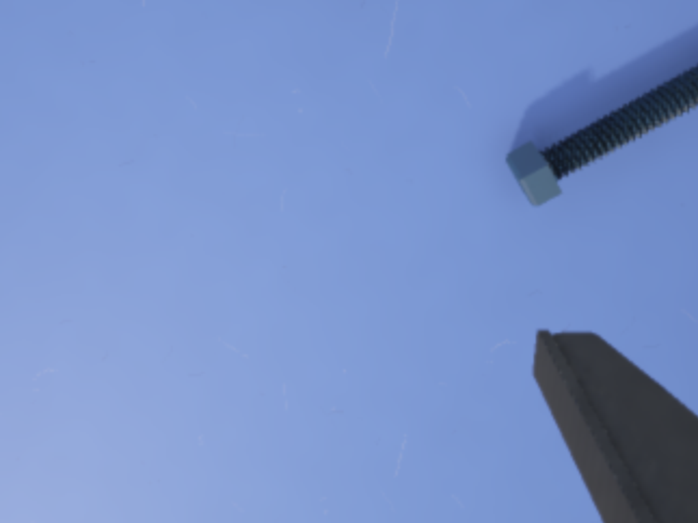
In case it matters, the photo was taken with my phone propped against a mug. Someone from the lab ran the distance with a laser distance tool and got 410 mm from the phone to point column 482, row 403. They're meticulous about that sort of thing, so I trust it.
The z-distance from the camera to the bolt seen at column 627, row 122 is 327 mm.
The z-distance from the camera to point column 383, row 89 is 331 mm.
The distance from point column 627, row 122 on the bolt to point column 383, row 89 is 99 mm.
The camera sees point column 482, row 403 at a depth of 410 mm.
